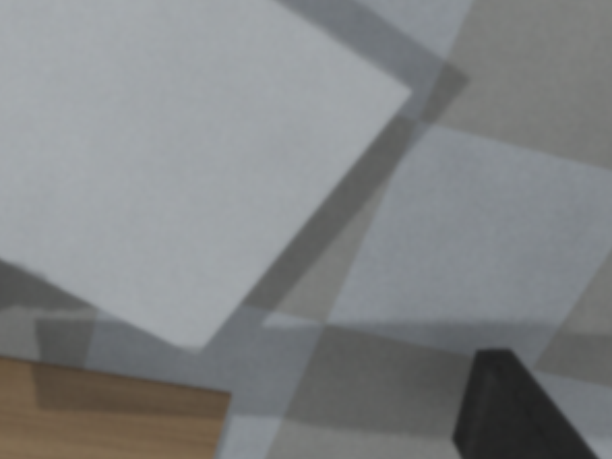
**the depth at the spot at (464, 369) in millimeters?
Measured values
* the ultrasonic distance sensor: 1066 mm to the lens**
about 124 mm

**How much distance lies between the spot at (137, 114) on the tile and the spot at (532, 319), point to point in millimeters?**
about 74 mm

